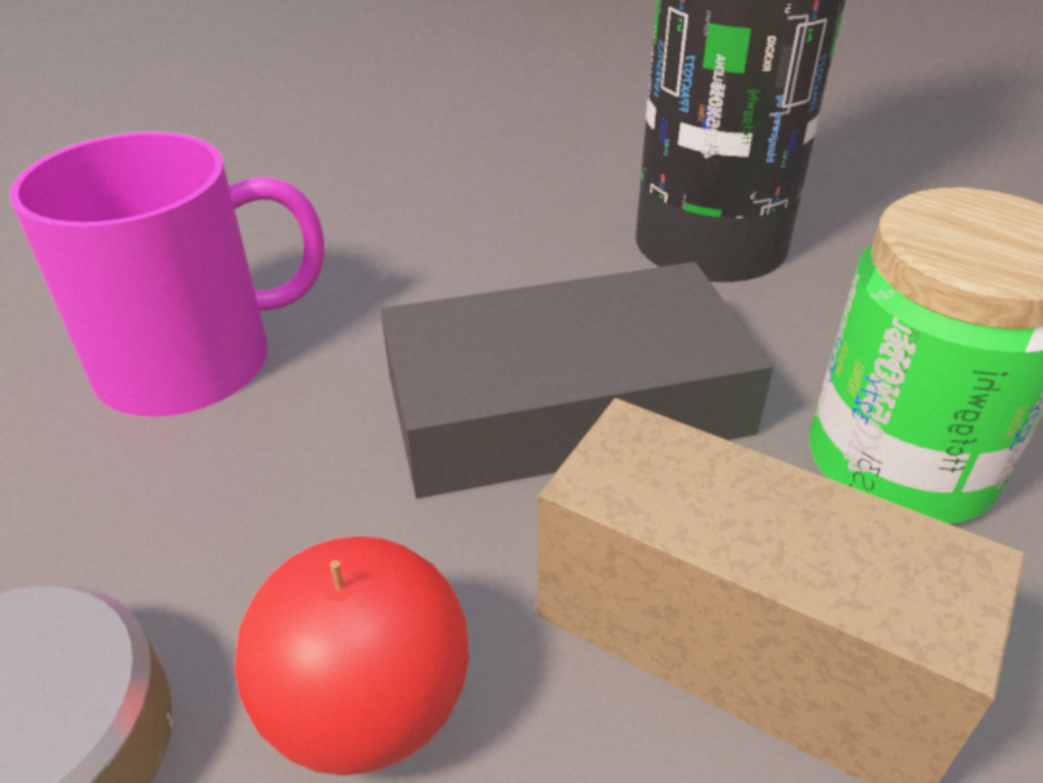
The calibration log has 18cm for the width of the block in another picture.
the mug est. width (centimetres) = 11.4
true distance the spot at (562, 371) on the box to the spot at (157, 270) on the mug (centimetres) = 16.8
